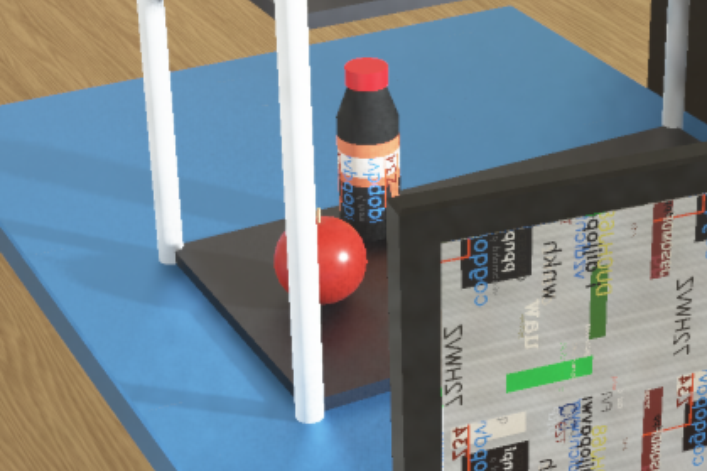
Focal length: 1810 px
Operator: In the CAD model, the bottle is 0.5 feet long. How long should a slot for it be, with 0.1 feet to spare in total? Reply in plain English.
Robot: Going by the figure you gave, it's 0.6 feet.
